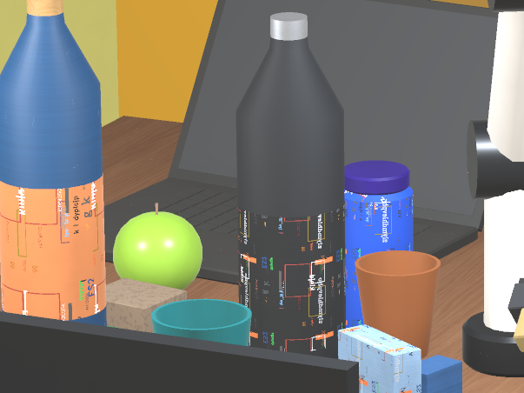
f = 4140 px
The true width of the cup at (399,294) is 0.06 m.
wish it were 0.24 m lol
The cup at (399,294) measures 0.06 m across.
